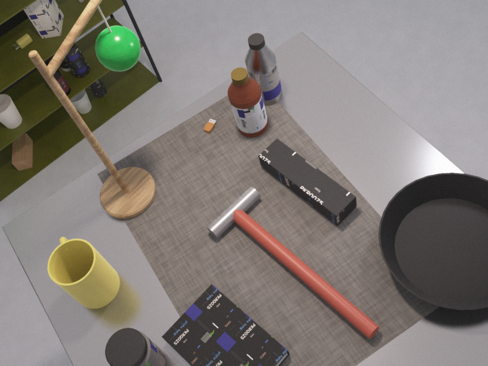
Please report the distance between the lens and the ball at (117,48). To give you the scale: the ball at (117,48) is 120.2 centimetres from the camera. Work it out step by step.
Distance = 120.2 cm (your figure)
Answer: 120.2 cm
